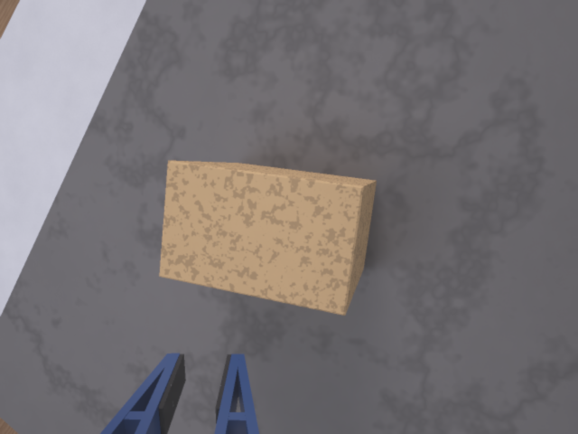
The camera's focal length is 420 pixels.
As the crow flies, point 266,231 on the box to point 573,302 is 18.1 cm.
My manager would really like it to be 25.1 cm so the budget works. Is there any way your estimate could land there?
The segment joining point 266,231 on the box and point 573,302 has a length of 18.1 cm.
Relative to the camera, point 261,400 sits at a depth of 29.2 cm.
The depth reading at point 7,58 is 31.8 cm.
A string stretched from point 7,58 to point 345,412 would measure 35.8 cm.
